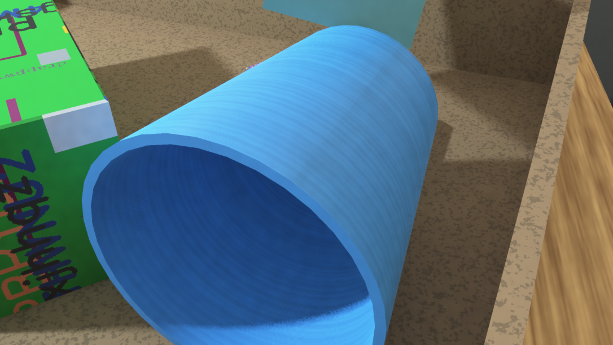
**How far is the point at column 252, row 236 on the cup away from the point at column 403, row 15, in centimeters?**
Around 9.9 centimetres

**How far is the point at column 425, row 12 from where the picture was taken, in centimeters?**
Around 34.3 centimetres

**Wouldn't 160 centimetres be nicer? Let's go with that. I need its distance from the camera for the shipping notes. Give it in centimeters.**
Around 34.3 centimetres

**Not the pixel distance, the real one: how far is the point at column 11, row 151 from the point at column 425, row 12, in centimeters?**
Around 23.8 centimetres

